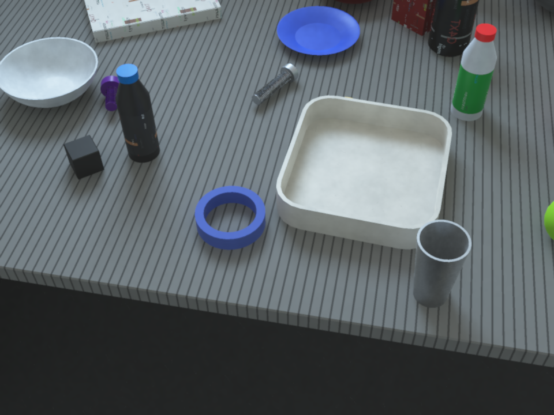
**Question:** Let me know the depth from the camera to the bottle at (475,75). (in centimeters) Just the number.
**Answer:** 110.4

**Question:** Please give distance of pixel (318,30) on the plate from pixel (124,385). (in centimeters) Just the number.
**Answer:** 99.5

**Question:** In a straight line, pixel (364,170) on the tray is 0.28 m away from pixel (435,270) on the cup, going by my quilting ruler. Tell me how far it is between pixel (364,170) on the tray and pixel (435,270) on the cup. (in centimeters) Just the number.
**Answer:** 28

